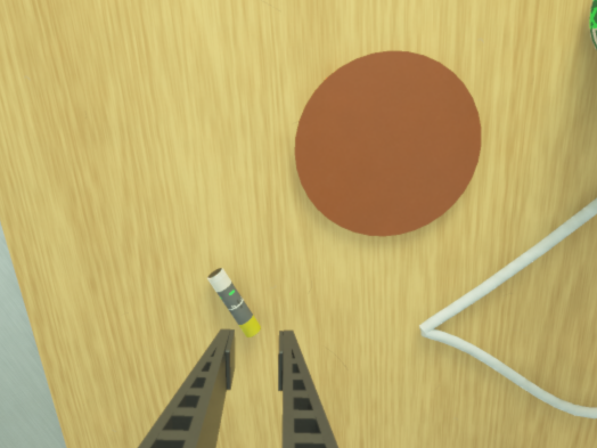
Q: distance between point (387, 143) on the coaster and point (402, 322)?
10.9 centimeters.
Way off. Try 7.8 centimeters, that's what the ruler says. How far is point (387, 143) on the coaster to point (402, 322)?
7.8 centimeters.
